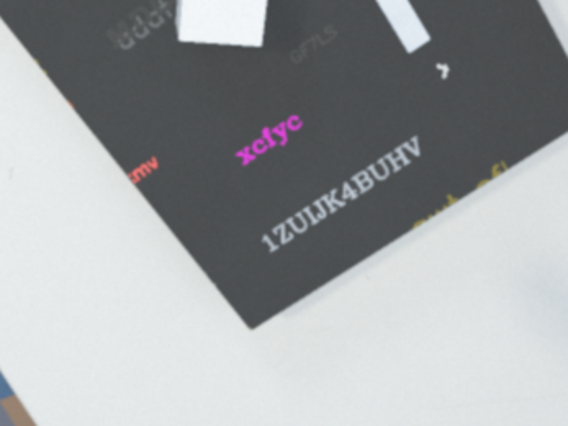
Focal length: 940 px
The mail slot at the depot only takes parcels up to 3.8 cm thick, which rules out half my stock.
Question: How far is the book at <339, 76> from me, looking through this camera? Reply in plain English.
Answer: Roughly 35.9 cm.

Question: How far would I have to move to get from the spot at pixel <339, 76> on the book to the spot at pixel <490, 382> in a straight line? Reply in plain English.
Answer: approx 19 cm

